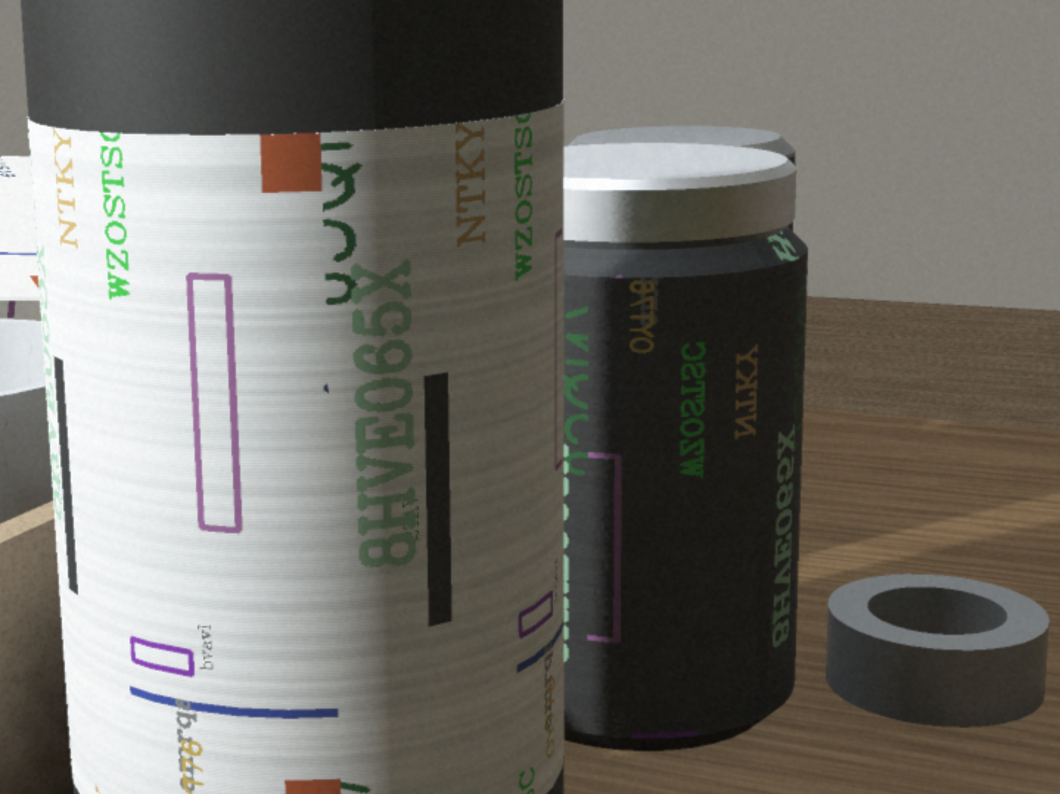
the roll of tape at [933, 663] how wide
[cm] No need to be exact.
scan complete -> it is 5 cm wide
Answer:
5 cm
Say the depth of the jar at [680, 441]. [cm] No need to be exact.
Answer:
The depth is 40 cm.
